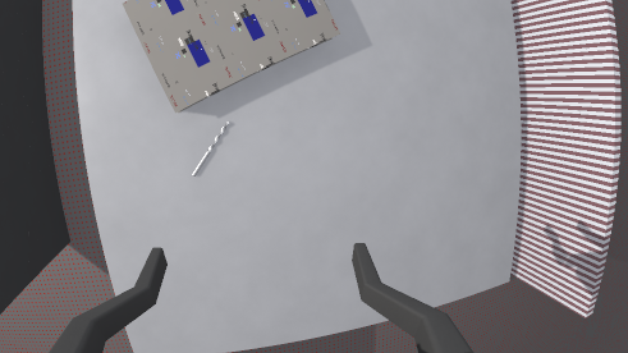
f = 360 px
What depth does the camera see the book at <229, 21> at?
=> 355 mm.
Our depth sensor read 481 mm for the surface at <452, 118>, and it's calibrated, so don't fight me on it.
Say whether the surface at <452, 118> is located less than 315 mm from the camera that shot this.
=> No.
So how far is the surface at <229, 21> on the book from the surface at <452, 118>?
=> 320 mm.
